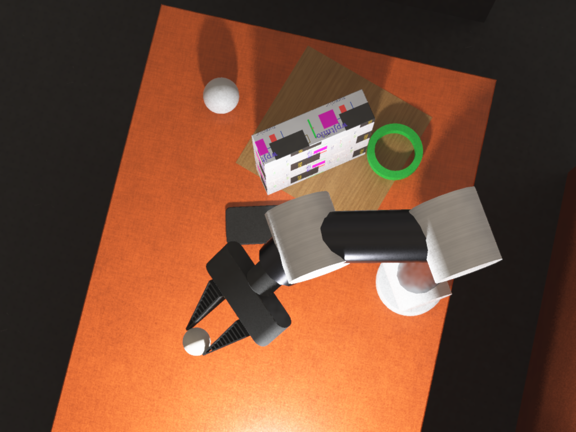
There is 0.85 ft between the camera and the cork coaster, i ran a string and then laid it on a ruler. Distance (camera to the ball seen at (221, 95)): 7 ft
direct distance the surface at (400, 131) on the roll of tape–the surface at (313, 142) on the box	1 ft
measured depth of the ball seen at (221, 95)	7 ft
